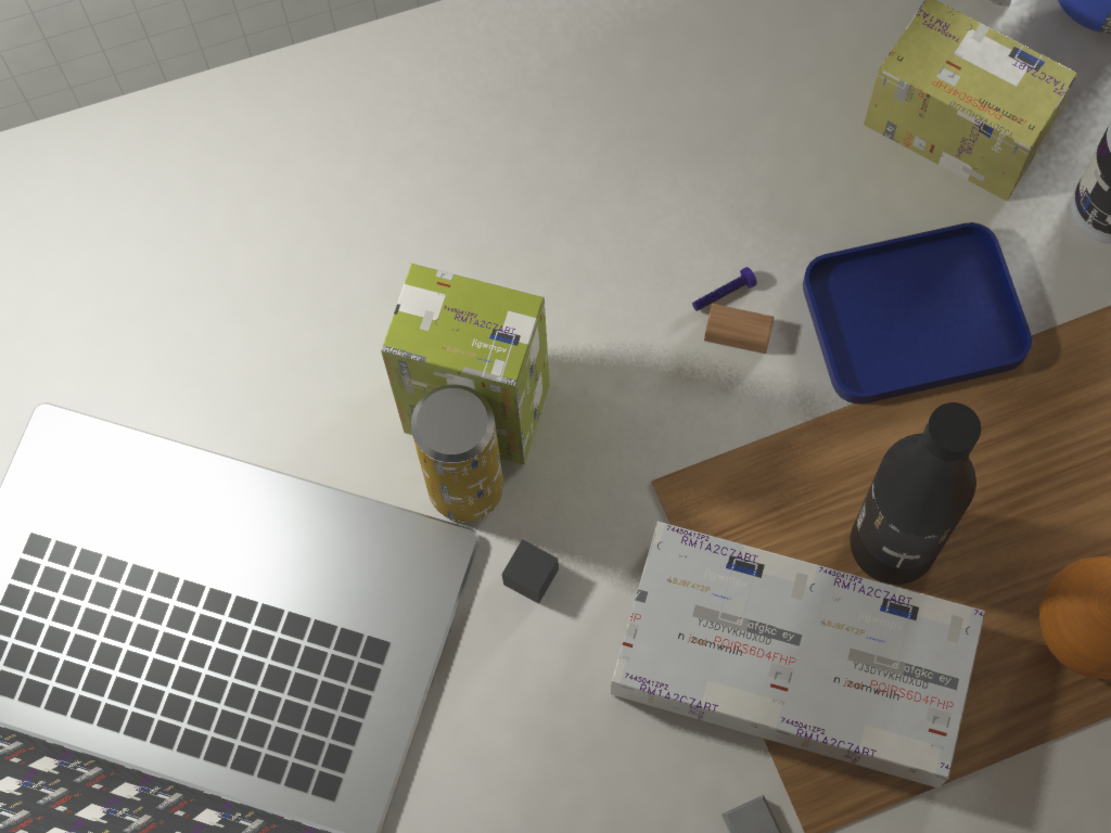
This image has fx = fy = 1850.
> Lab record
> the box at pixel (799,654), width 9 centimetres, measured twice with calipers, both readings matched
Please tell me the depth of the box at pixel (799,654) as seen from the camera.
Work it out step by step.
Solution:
True span = 9.0 cm (as stated)
Endpoints: (776, 741), (826, 567)
Apparent span = √((826 − 776)² + (741 − 567)²) = 181 px
Distance from the camera = focal length × true span / apparent span = 1850 × 9.0 / 181 = 92.0 cm
